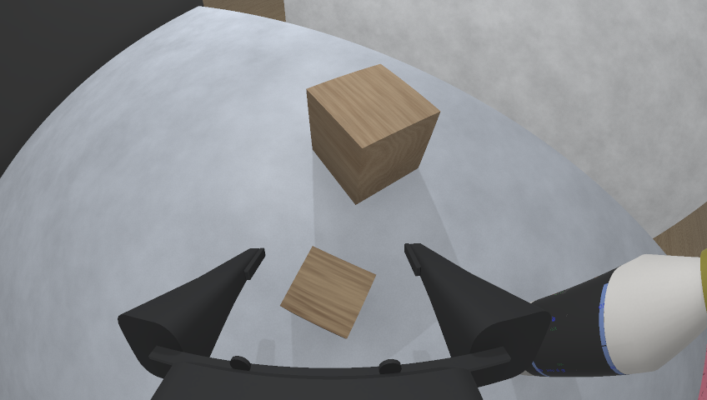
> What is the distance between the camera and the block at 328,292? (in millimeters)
122
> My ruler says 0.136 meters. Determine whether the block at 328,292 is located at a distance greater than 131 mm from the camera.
Yes.
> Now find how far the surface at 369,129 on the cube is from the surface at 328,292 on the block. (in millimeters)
95
